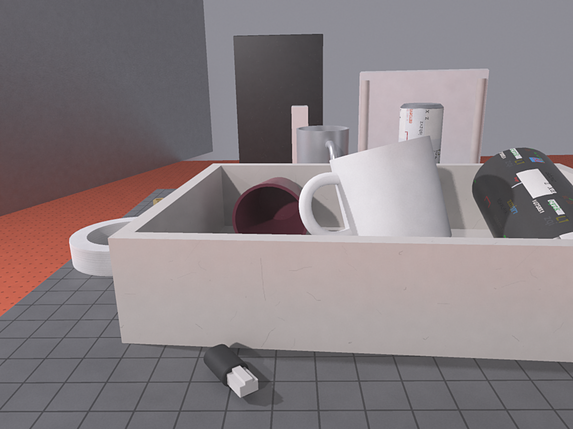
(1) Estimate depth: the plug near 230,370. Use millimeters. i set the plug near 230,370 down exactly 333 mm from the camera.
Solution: Along the camera's viewing axis, the plug near 230,370 is 333 mm out.
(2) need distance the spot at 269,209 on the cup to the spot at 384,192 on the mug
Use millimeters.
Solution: The straight-line distance between the spot at 269,209 on the cup and the spot at 384,192 on the mug is 244 mm.
